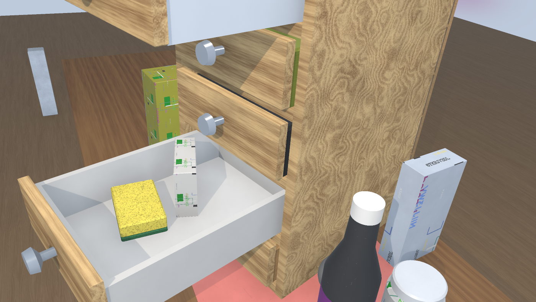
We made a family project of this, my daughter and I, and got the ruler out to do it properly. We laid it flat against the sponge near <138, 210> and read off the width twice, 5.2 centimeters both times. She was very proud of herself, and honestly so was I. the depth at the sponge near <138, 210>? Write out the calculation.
Actual size ≈ 5.2 cm (your figure)
Opposite edges: (115, 214), (161, 204)
Apparent size = √((161 − 115)² + (214 − 204)²) = 47 px
Focal length ≈ 410 px
Depth = focal length × actual size ÷ apparent size = 410 × 5.2 ÷ 47 = 45.4 cm
